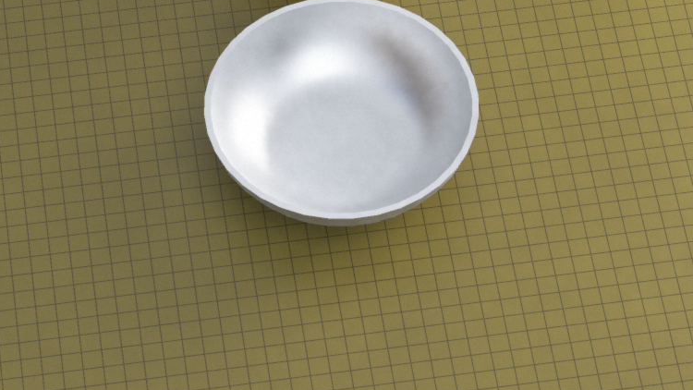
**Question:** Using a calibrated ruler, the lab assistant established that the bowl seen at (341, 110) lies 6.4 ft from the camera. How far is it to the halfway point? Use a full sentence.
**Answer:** It works out to 3.2 ft.

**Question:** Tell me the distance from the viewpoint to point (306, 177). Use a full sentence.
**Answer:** Measured from the camera, point (306, 177) is 6.3 ft away.

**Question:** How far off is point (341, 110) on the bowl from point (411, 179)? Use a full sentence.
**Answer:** Taking depth into account, point (341, 110) on the bowl and point (411, 179) are 0.2 ft apart.

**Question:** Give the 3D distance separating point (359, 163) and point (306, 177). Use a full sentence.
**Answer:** The Euclidean distance from point (359, 163) to point (306, 177) measures 0.1 ft.

